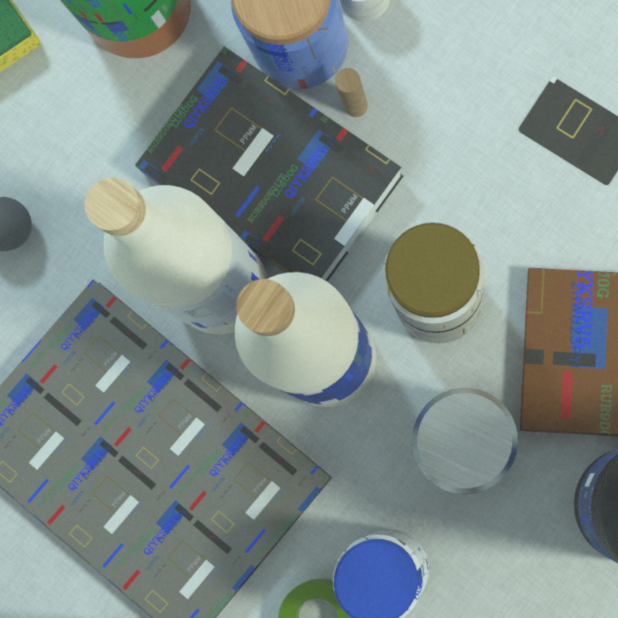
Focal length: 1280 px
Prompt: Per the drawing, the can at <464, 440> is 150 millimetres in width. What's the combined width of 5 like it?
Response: 750 millimetres

